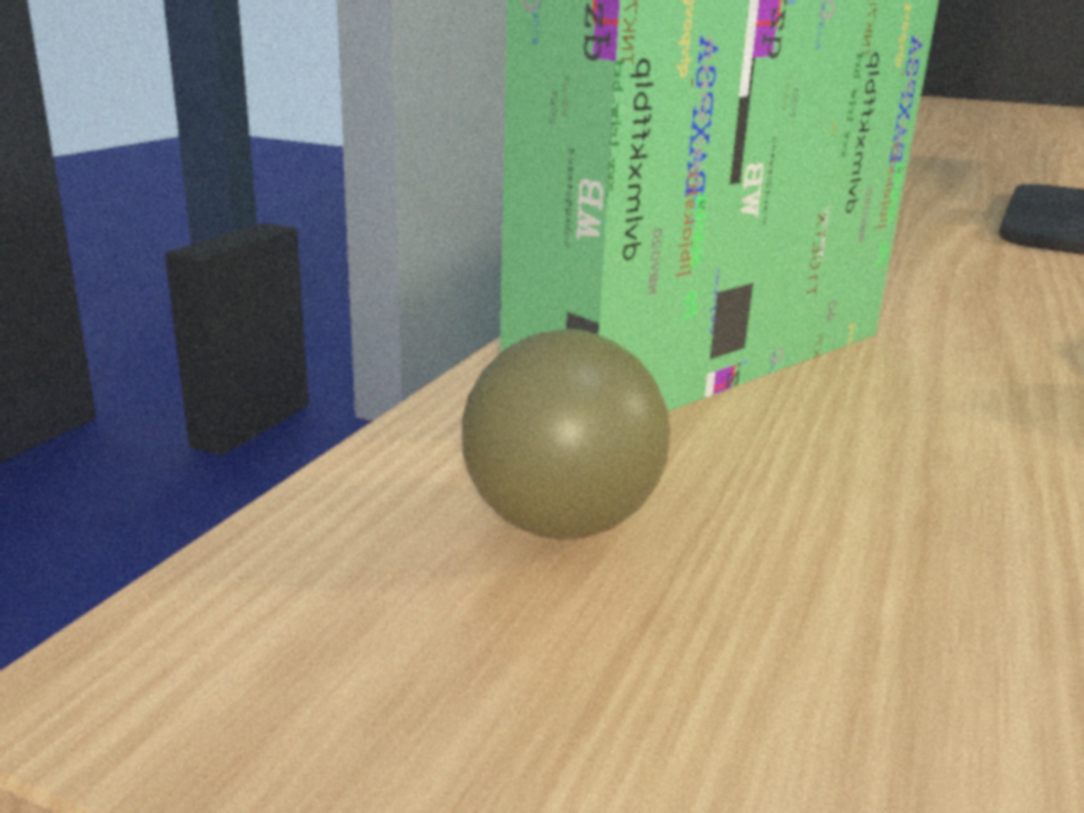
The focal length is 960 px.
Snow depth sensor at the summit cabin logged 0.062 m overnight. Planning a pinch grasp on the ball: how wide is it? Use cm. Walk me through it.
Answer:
Depth ≈ 26.4 cm
Edge pixels: (463, 434), (669, 434)
Span in pixels = 669 − 463 = 206 px
Real span = depth × span in pixels ÷ focal length = 26.4 × 206 ÷ 960 = 5.7 cm
